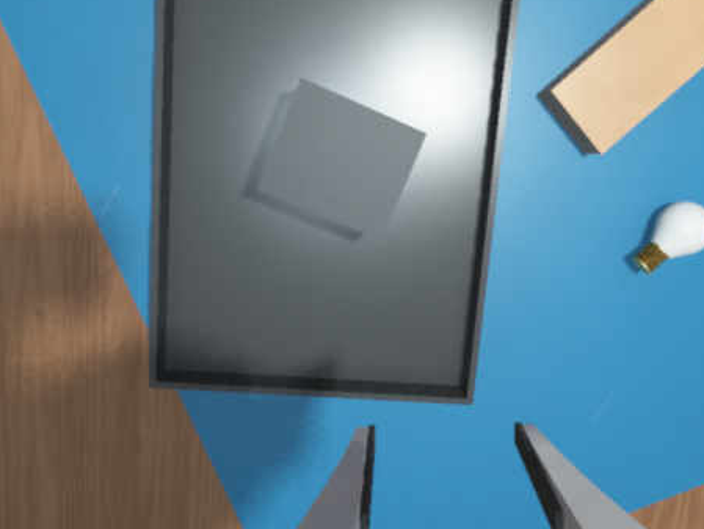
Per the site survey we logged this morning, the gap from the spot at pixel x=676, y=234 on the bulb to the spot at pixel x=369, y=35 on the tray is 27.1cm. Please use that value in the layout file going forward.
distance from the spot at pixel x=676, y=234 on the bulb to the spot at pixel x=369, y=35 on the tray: 27.1cm
